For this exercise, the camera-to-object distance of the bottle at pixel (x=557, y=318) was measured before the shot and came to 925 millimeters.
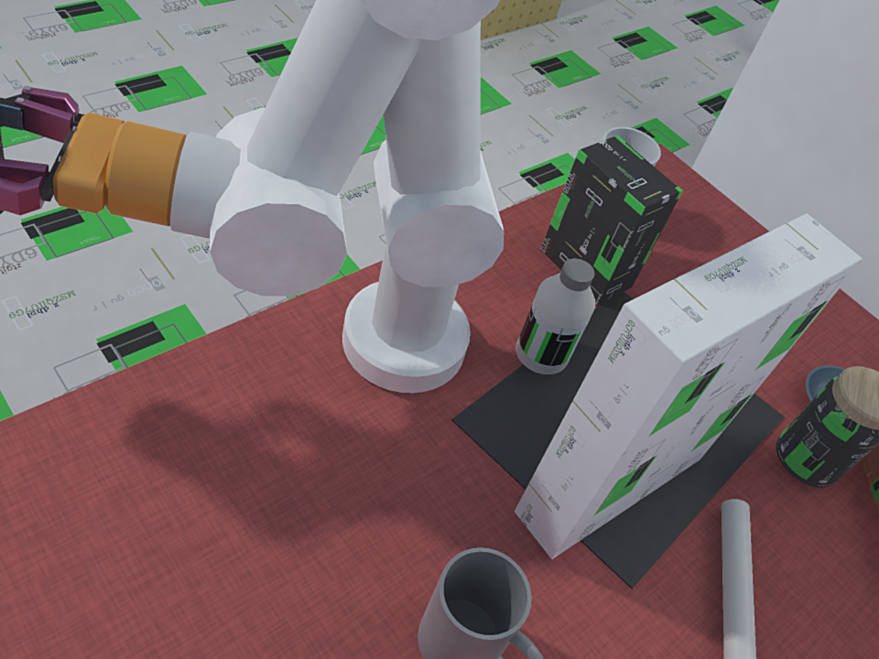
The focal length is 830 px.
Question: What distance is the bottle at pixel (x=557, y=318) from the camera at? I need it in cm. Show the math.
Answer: Distance = 92.5 cm (as stated)
There's nothing to calculate: the depth is 92.5 cm.
